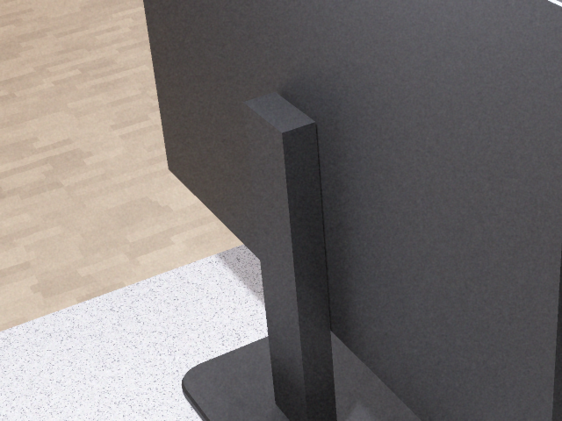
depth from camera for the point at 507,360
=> roughly 654 mm
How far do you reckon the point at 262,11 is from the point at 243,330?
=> roughly 349 mm
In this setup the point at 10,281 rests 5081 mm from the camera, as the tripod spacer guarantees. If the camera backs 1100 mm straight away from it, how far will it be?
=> 6181 mm
